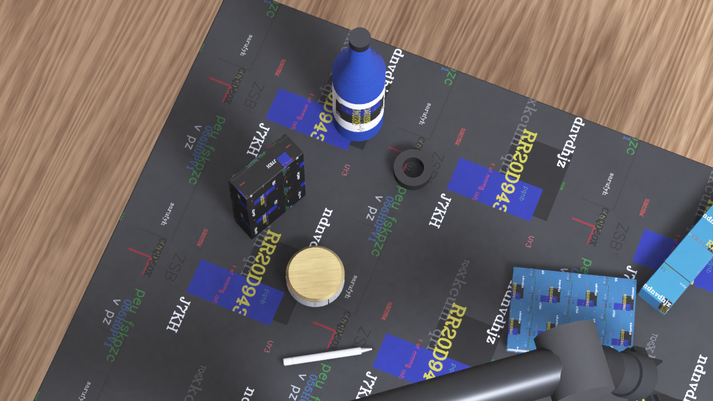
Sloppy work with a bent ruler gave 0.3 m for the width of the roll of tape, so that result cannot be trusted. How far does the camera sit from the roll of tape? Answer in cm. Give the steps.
Actual size ≈ 5.8 cm
Endpoints: (393, 169), (432, 169)
Size in pixels = 432 - 393 = 39 px
Focal length ≈ 1930 px
Depth = focal length × actual size / size in pixels = 1930 × 5.8 / 39 = 287.0 cm
